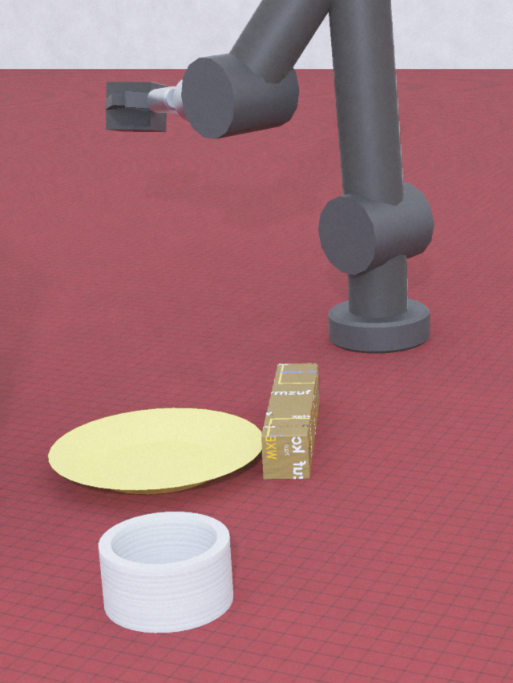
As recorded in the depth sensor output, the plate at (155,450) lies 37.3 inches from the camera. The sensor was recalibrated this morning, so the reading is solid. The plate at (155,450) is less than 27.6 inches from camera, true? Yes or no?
no
